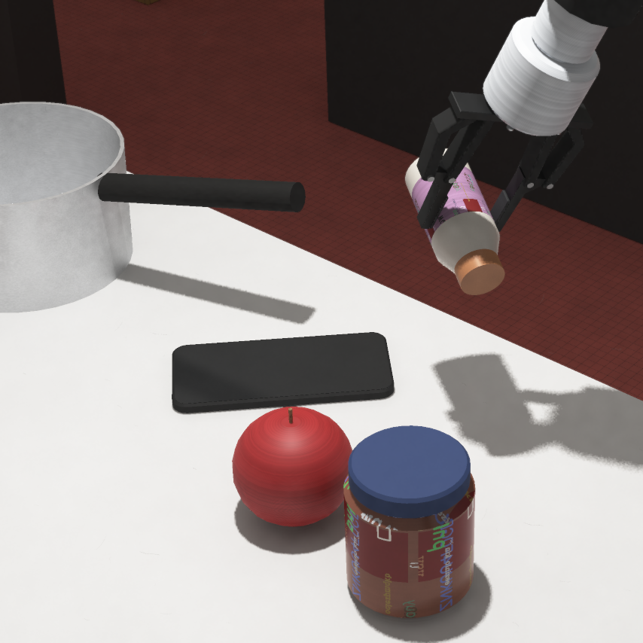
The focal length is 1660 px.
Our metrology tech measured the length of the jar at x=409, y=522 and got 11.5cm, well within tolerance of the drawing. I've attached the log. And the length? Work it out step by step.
True size ≈ 11.5 cm (as stated)
There's nothing to calculate: the length is 11.5 cm.
